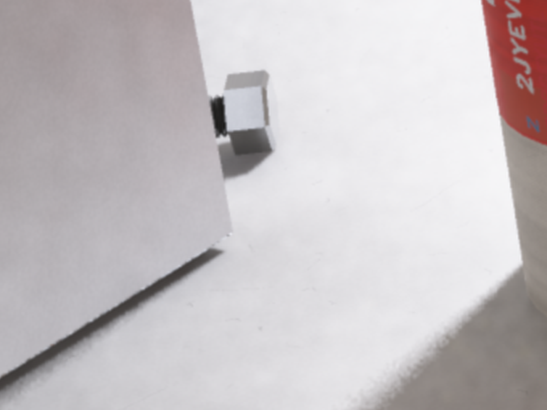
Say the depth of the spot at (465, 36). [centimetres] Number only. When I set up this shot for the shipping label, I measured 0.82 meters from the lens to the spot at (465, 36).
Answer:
82
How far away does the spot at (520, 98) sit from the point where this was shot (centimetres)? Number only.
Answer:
69.2
